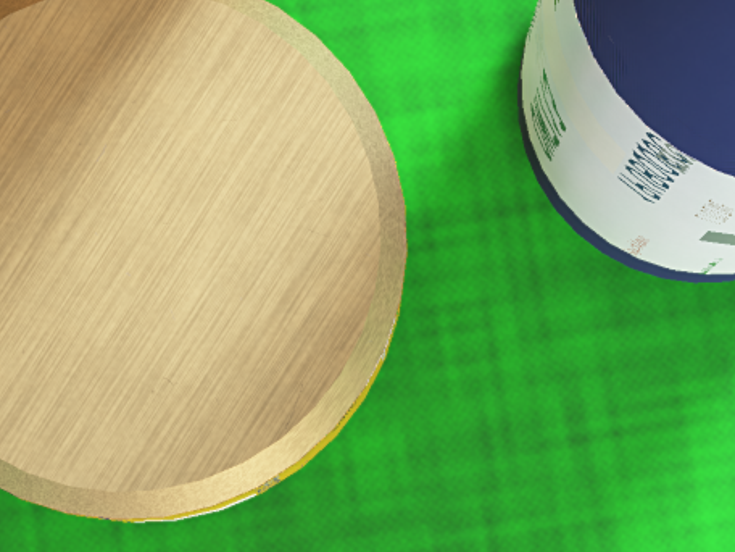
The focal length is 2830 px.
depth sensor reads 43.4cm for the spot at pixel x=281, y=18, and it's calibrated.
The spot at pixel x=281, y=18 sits 43.4cm from the camera.
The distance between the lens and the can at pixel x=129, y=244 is 42.8cm.
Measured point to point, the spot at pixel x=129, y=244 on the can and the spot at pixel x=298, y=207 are 2.6cm apart.
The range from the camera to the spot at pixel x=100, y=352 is 42.6cm.
